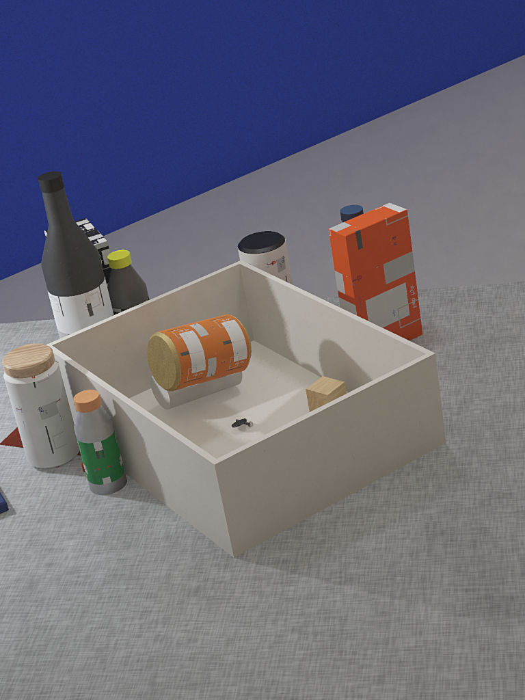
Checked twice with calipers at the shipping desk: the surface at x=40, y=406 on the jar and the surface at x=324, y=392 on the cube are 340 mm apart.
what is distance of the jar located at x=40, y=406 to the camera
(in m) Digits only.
1.72
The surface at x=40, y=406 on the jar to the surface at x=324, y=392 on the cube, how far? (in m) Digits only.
0.34
